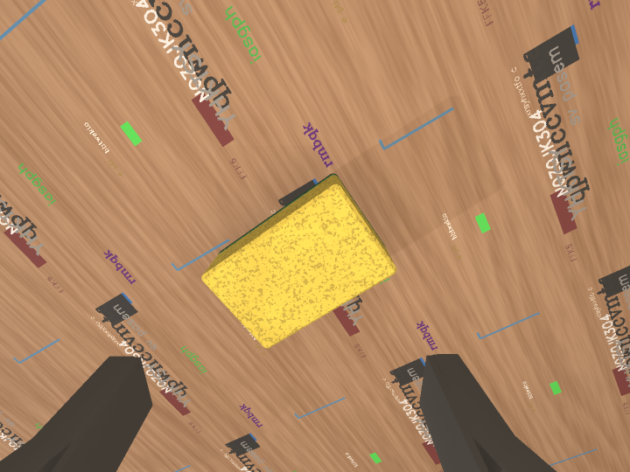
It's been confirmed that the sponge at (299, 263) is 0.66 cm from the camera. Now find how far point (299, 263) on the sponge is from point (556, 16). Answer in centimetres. 18.8 cm
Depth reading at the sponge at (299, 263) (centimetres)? That 0.66 cm doesn't fit this picture. I'd estimate 17.8 cm.
